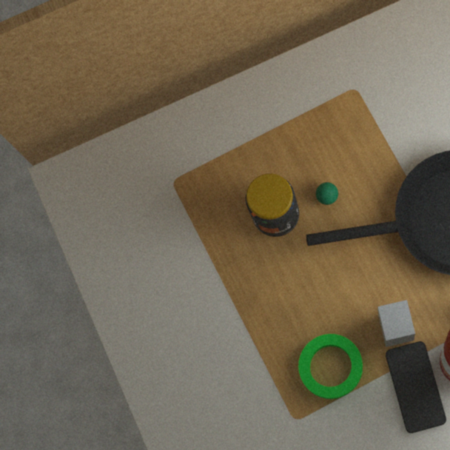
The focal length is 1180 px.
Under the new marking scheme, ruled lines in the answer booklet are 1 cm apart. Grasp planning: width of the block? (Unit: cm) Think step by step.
Distance from the camera ≈ 207.9 cm
Edge pixels: (381, 326), (412, 319)
Size in pixels = √((412 − 381)² + (326 − 319)²) = 32 px
Actual size = distance from the camera × size in pixels / focal length = 207.9 × 32 / 1180 = 5.6 cm
